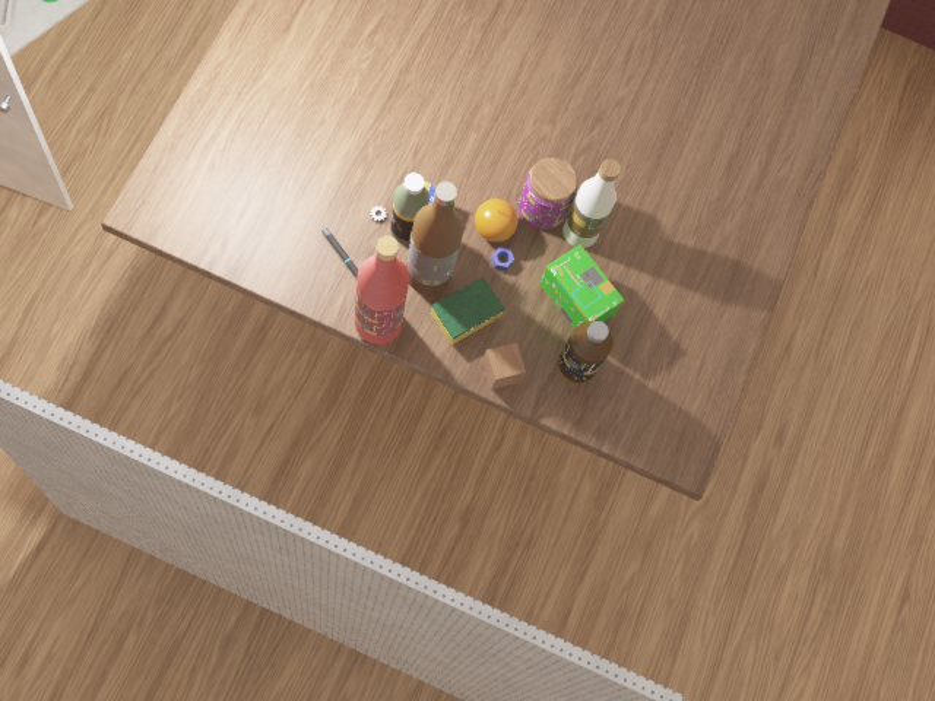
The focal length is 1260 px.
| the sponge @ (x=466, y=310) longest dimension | 0.1 metres. |
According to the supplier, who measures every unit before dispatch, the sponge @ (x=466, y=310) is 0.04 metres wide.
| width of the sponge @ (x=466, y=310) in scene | 0.04 metres. |
